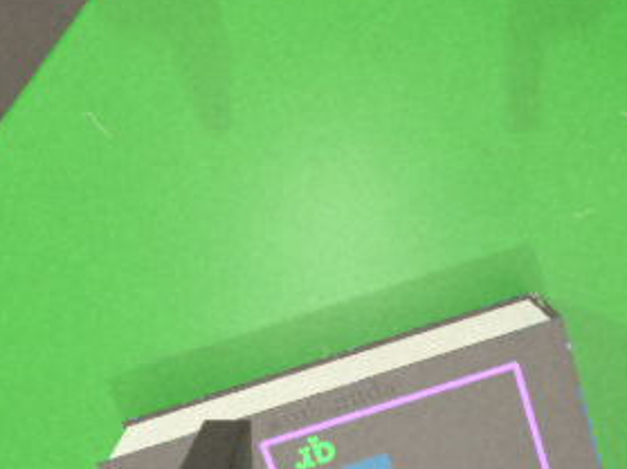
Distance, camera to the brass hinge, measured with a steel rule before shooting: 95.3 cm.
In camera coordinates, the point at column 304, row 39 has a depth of 19.7 cm.
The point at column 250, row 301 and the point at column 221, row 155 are 5.1 cm apart.
